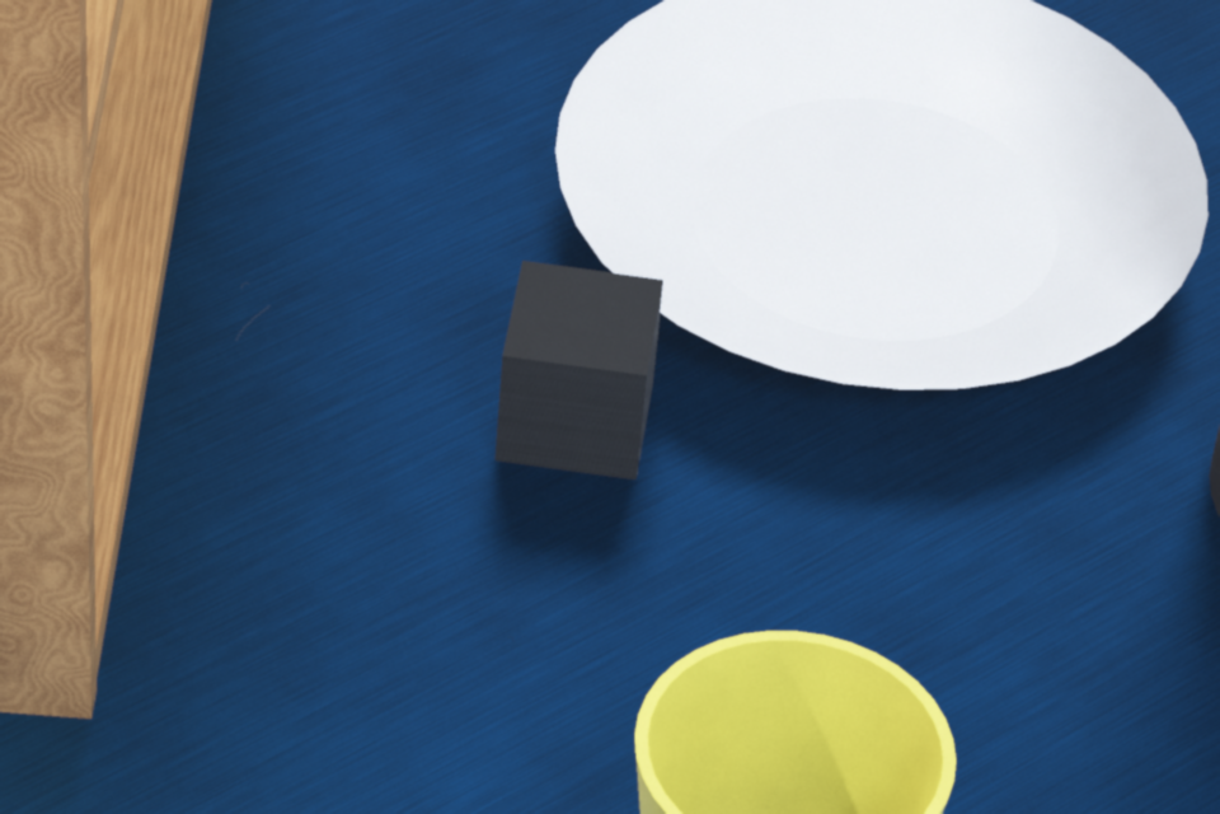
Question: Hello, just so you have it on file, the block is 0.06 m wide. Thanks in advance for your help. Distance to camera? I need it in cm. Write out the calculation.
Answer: Physical size = 6.0 cm (from the question)
Edge pixels: (502, 359), (653, 380)
Size in the image = sqrt((653 - 502)^2 + (380 - 359)^2) = 152 px
Focal length: about 4400 px
Distance from the camera = focal length * physical size / size in the image = 4400 * 6.0 / 152 = 173.7 cm
